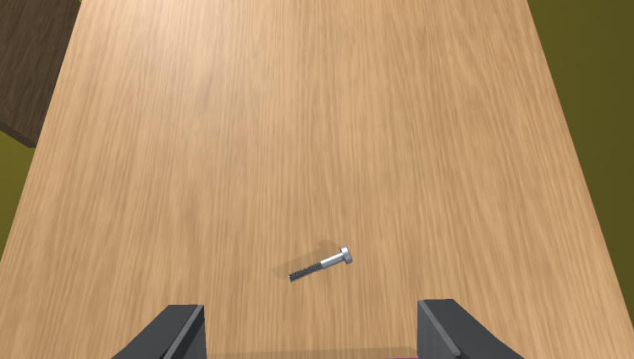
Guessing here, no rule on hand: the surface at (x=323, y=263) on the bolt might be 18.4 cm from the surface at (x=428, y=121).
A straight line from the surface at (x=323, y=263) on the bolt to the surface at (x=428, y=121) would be 17.9 cm long.
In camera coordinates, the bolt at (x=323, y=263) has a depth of 31.2 cm.
